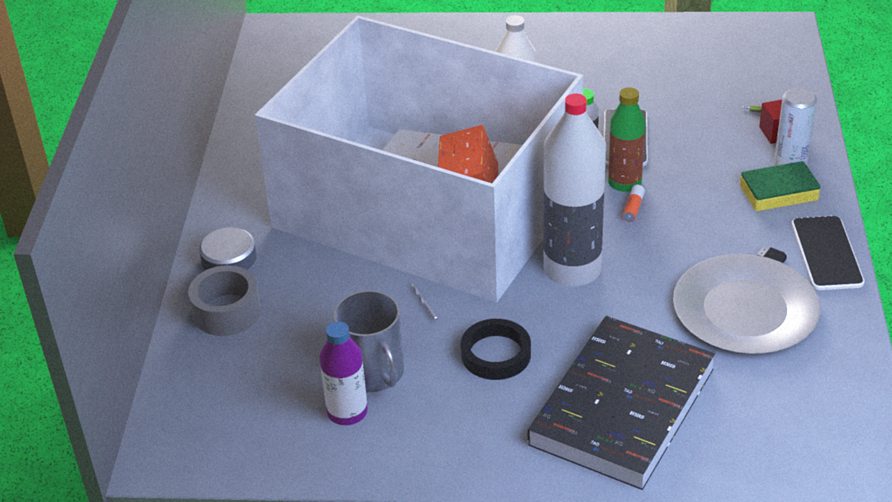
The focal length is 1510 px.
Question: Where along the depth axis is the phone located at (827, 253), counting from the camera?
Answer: 2.28m

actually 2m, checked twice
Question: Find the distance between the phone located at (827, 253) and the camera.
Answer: 2m

